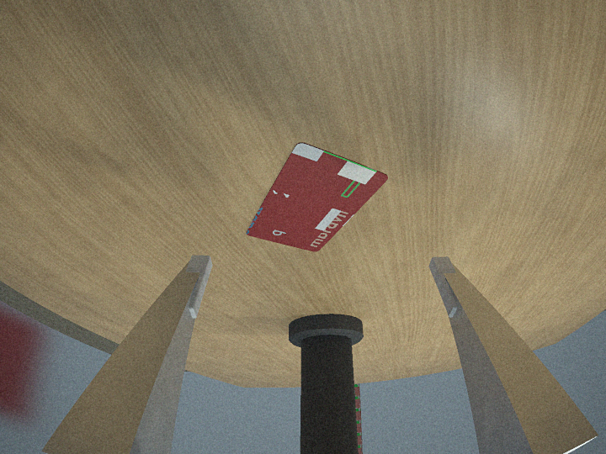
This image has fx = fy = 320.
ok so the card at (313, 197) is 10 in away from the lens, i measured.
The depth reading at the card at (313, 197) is 10 in.
